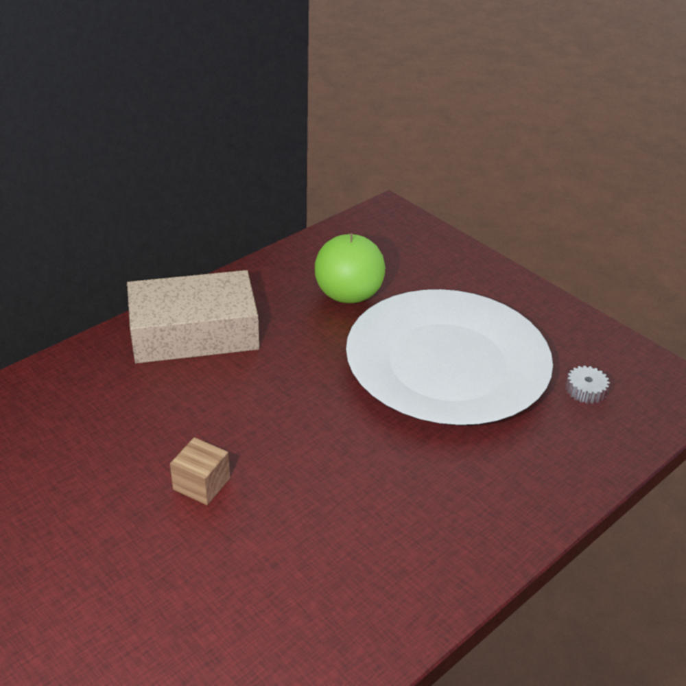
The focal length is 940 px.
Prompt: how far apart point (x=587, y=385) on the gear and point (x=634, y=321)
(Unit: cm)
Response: 125.3cm

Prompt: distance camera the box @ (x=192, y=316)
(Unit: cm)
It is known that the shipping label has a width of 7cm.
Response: 96.2cm

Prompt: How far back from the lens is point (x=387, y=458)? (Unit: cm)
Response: 88.4cm

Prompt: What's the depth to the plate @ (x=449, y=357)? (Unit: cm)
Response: 99.3cm

